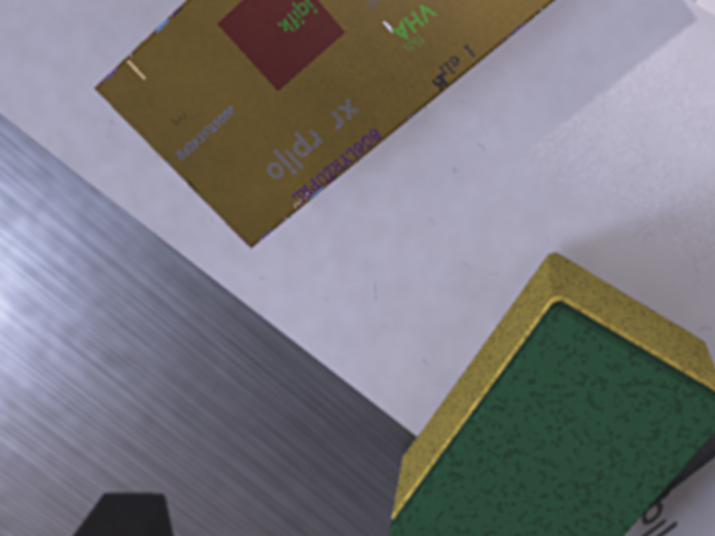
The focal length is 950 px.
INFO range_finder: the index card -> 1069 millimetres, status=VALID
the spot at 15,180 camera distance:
278 millimetres
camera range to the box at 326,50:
217 millimetres
